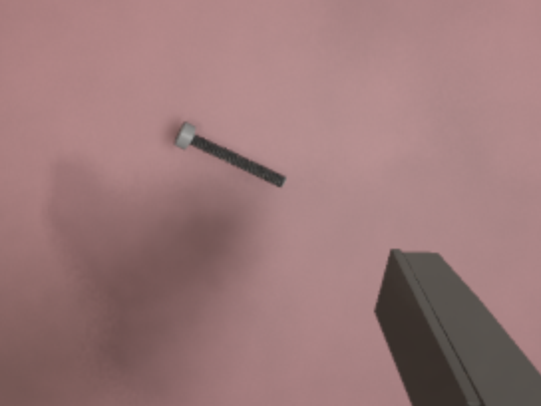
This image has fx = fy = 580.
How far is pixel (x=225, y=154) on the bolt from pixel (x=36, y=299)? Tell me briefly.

Around 69 millimetres, point to point.

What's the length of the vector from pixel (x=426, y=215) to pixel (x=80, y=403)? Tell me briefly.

About 117 millimetres apart.

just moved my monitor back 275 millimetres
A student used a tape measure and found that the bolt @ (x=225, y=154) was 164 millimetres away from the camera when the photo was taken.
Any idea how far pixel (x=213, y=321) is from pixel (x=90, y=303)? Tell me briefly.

It comes to 37 millimetres.

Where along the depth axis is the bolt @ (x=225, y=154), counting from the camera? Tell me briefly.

The depth is 164 millimetres.

